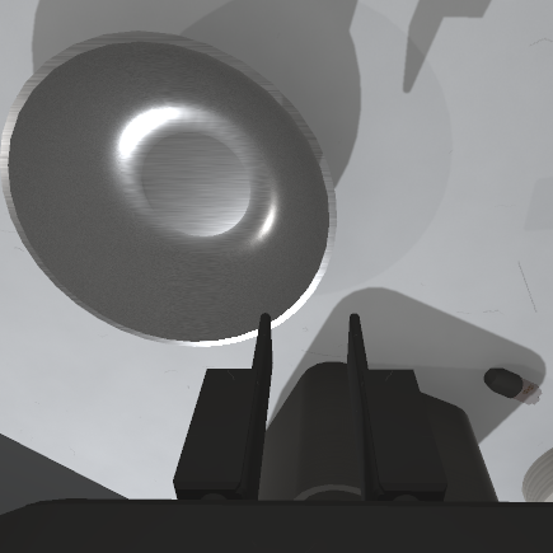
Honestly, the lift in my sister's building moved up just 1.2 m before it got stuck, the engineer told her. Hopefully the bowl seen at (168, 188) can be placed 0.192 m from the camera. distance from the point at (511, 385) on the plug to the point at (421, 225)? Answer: About 0.114 m.
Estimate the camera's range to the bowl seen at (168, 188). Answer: About 0.204 m.
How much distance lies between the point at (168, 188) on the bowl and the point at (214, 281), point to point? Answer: About 0.051 m.
